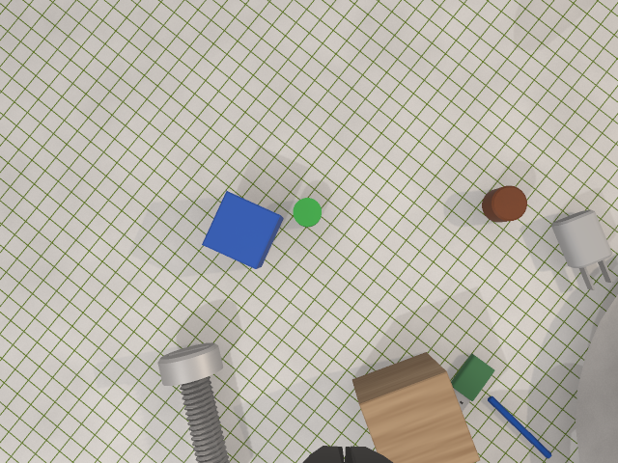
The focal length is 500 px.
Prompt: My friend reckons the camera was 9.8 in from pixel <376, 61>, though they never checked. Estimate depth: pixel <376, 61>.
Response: 13.3 in

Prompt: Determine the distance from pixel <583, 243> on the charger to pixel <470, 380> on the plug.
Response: 4.4 in

